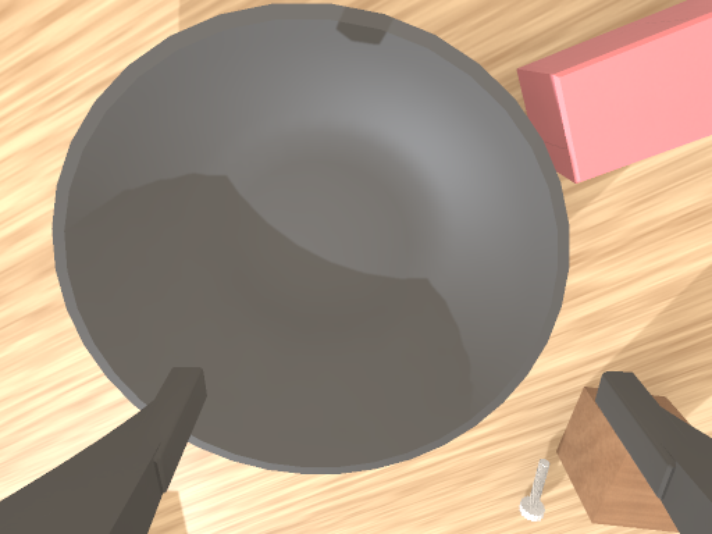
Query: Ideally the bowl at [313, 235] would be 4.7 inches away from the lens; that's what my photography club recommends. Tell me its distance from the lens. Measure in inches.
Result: around 6 inches
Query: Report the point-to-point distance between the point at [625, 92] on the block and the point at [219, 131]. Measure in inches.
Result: around 4 inches
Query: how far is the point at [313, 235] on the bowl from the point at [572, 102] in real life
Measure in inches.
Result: around 3.1 inches
